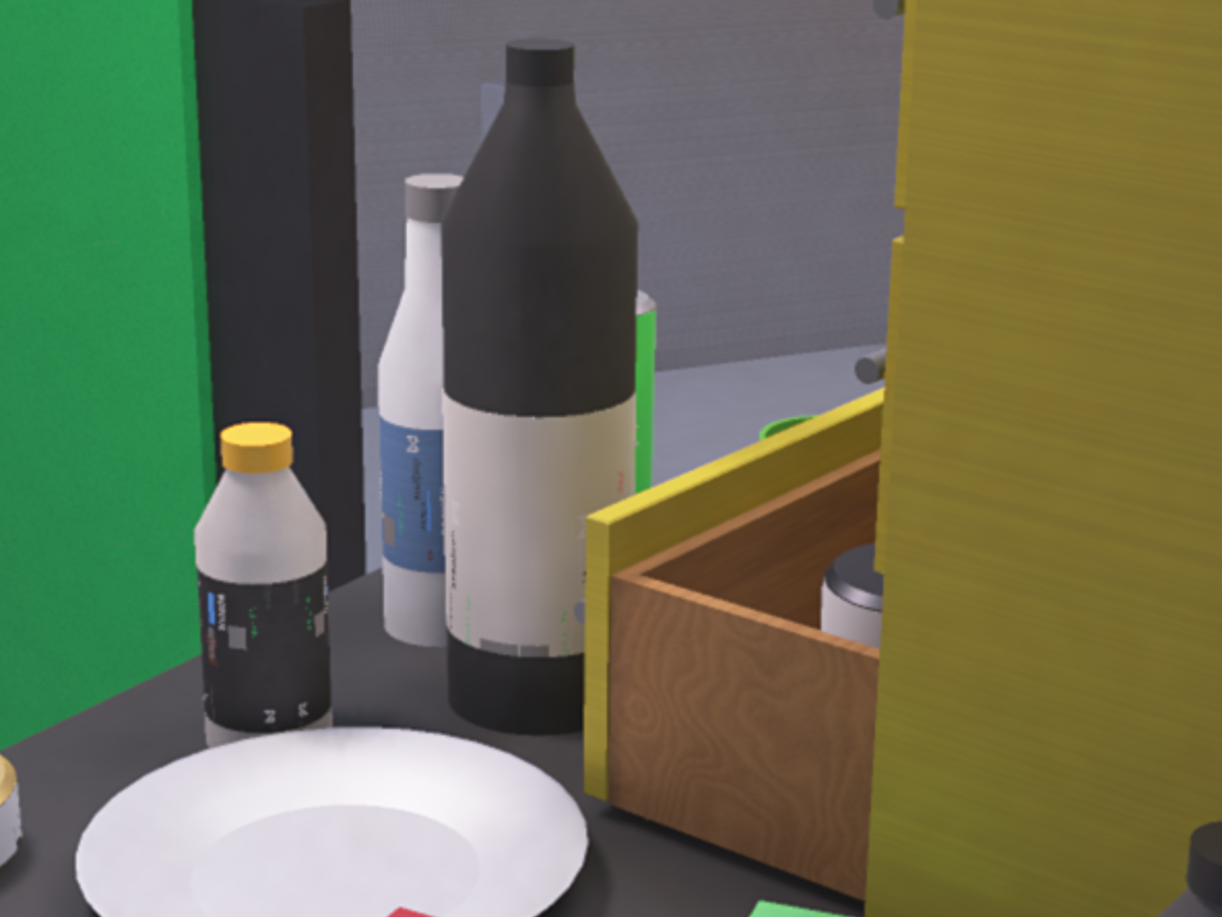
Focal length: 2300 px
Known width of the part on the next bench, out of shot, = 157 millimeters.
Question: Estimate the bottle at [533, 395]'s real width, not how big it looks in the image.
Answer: 85 millimeters.

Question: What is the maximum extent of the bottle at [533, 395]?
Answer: 315 millimeters.

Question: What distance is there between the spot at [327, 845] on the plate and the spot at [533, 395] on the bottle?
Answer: 213 millimeters.

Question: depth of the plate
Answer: 954 millimeters.

